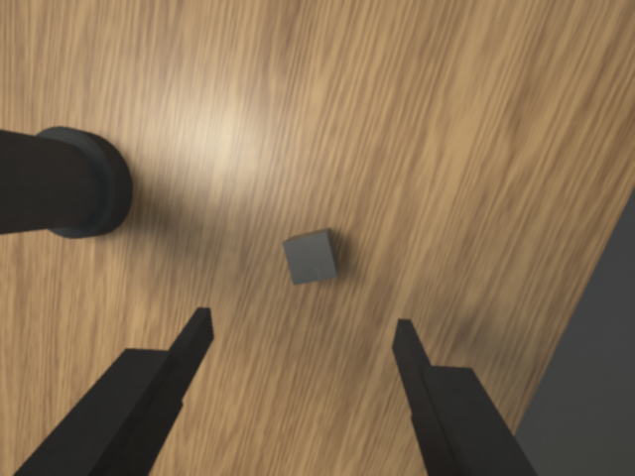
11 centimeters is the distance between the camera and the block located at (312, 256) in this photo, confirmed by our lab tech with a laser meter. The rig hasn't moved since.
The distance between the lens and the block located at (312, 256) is 11 centimeters.
